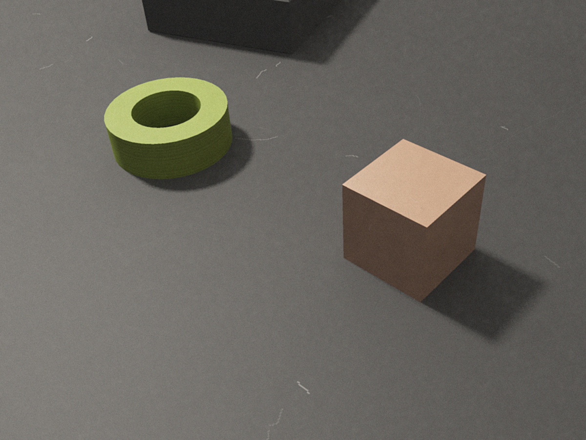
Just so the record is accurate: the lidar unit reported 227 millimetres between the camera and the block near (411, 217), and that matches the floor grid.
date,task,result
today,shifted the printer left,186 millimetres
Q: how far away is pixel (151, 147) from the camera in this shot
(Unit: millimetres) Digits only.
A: 299
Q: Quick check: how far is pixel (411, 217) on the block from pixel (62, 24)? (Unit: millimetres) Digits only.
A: 306
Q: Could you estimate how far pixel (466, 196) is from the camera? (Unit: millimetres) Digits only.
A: 236
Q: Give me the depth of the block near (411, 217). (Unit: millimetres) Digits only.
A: 227
